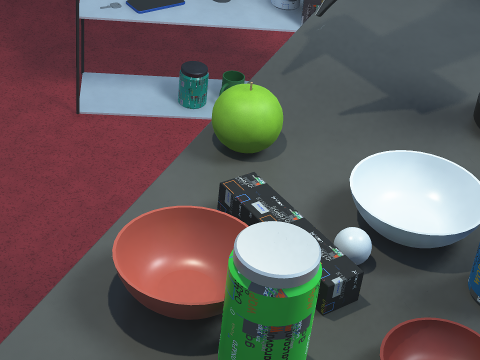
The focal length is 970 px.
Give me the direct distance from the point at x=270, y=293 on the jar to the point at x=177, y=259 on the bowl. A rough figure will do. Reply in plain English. About 21 centimeters apart.
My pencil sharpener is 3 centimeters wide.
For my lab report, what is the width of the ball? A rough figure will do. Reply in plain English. About 4 centimeters across.
